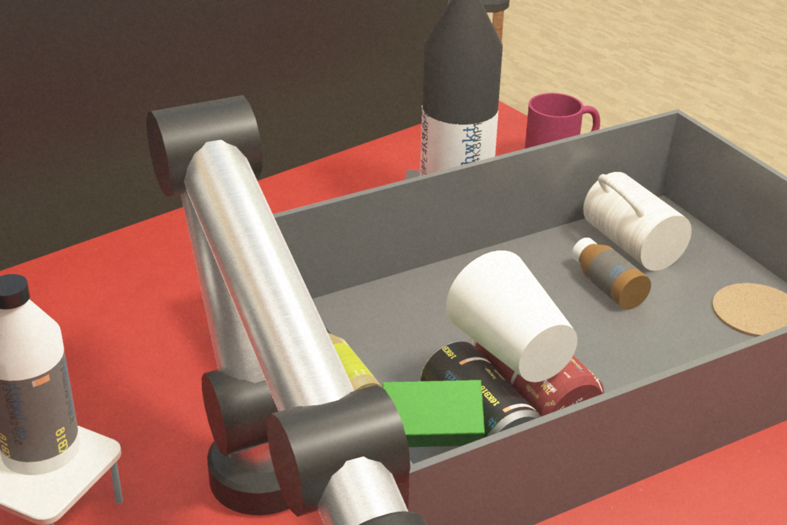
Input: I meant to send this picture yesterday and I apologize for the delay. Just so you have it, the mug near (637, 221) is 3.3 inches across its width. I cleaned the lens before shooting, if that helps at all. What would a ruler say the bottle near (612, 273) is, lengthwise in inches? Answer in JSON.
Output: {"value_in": 4.8}
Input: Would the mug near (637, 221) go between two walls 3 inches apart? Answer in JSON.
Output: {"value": false}
